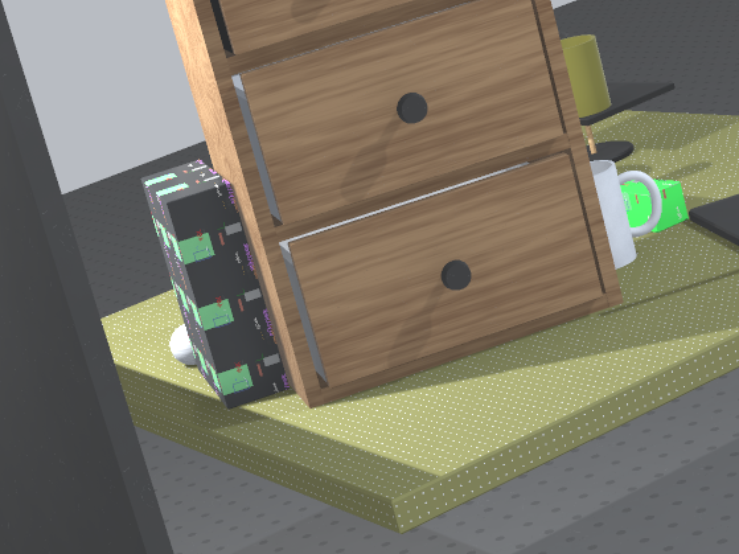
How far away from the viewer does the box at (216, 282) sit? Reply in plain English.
Along the camera's viewing axis, the box at (216, 282) is 6.2 ft out.
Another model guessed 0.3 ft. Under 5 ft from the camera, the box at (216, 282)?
No
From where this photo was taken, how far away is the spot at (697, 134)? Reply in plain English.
Relative to the camera, the spot at (697, 134) sits at a depth of 8 ft.
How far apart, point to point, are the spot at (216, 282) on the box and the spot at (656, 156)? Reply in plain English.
Straight-line distance, the spot at (216, 282) on the box to the spot at (656, 156): 2.4 ft.
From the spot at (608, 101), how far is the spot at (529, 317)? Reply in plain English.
Going straight from the spot at (608, 101) to the spot at (529, 317) covers 1.9 ft.
